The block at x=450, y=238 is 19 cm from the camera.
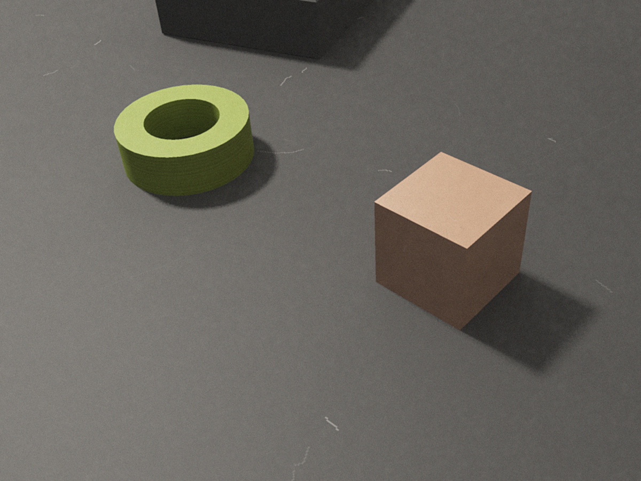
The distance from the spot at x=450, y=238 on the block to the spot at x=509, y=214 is 1.9 cm.
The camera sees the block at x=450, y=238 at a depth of 19 cm.
